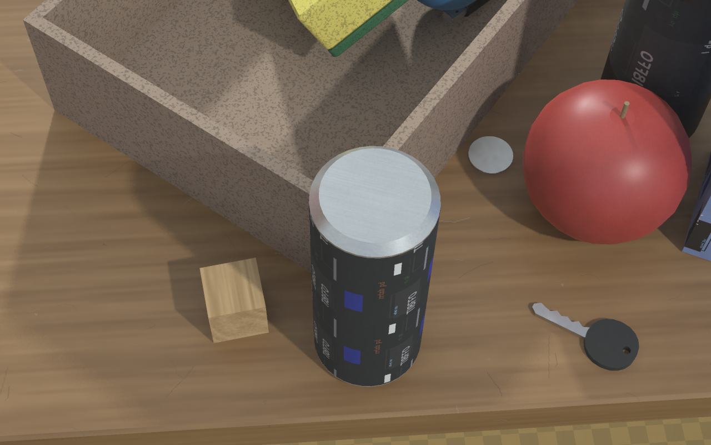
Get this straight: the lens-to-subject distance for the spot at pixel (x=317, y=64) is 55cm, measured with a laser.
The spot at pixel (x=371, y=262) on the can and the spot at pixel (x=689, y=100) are 20.3cm apart.
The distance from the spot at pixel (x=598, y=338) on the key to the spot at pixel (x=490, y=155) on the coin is 10.3cm.
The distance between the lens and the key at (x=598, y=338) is 47.4cm.
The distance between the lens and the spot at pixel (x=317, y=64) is 55cm.
